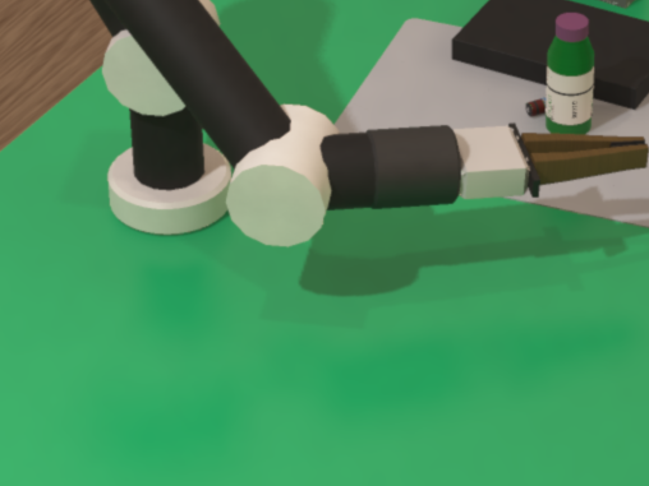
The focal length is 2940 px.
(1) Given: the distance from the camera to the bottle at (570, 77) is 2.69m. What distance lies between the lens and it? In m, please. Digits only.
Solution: 2.69
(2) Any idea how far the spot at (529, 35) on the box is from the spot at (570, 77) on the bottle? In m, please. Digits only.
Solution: 0.15
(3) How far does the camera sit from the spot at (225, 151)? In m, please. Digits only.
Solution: 2.47
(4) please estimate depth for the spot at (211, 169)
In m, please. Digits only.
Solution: 2.64
